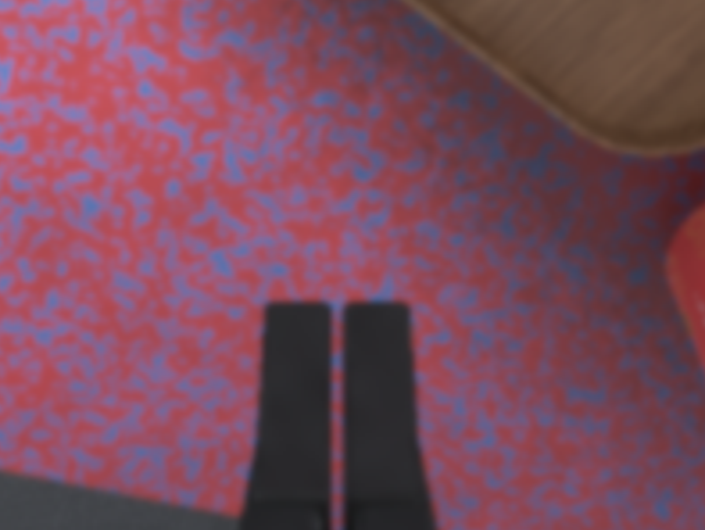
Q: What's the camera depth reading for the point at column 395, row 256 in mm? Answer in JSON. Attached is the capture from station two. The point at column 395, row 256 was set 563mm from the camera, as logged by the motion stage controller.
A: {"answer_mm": 563}
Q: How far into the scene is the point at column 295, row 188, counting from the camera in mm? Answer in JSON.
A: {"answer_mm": 535}
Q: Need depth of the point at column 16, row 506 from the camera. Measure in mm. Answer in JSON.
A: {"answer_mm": 2036}
